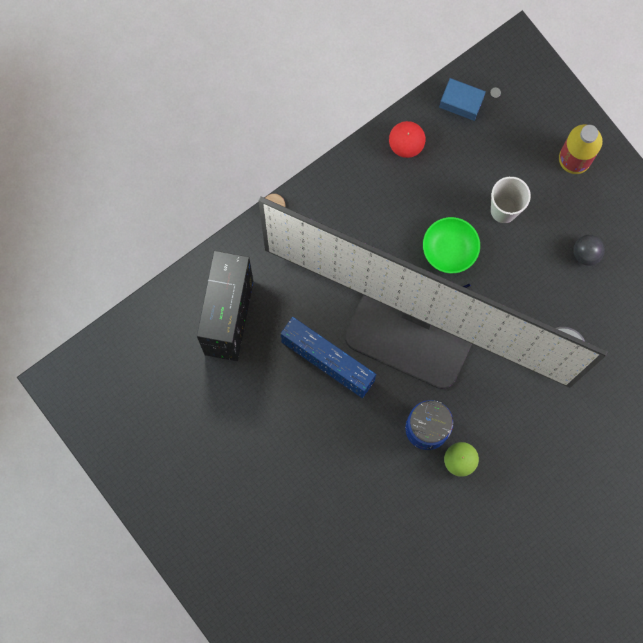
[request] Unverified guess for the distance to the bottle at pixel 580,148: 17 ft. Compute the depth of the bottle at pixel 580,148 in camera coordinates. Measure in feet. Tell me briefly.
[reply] Close to 9.8 ft.
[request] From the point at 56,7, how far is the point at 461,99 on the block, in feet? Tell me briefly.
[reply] About 4.4 ft apart.
